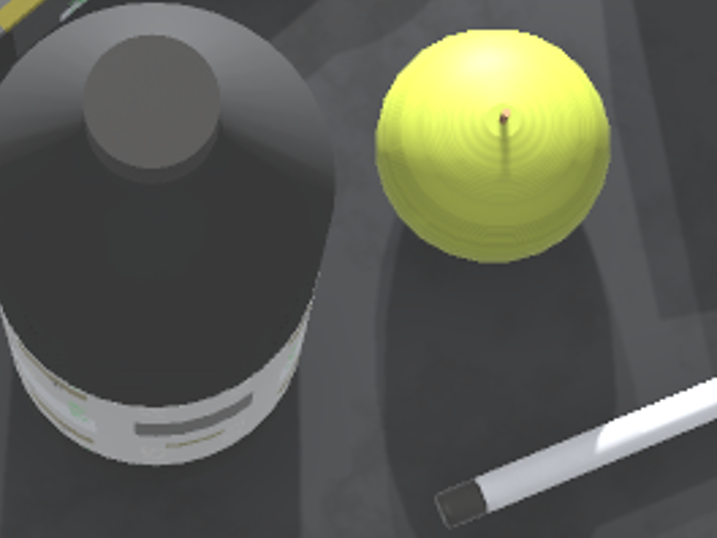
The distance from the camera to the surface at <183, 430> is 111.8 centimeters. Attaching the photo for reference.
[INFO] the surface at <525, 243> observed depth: 121.9 centimeters
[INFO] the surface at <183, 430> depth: 111.8 centimeters
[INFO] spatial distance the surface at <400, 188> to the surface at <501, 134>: 4.5 centimeters
